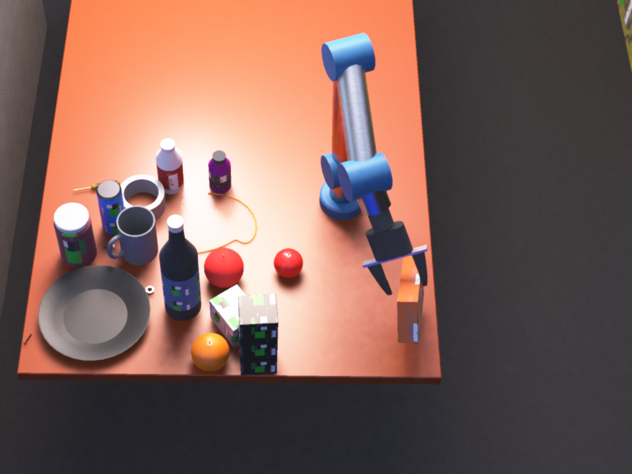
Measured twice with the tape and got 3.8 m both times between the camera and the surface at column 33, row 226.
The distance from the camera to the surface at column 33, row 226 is 3.8 m.
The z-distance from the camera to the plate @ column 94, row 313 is 2.6 m.
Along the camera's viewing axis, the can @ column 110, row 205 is 2.6 m out.
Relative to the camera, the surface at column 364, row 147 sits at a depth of 2.4 m.
